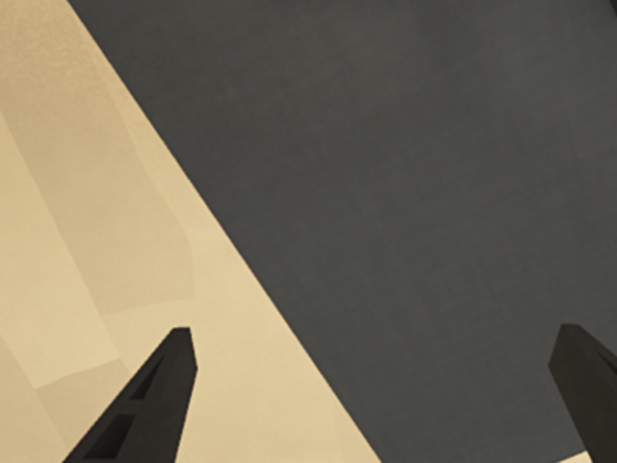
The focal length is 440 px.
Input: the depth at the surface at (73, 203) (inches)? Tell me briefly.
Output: Around 6 inches.
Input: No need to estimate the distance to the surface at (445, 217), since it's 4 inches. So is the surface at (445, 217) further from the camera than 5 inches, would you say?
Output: Nope.
